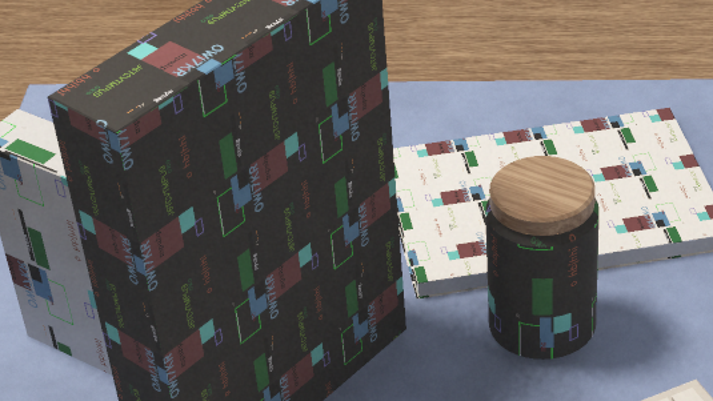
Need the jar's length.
roughly 137 mm
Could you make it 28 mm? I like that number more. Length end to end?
roughly 137 mm
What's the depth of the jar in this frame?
roughly 1086 mm
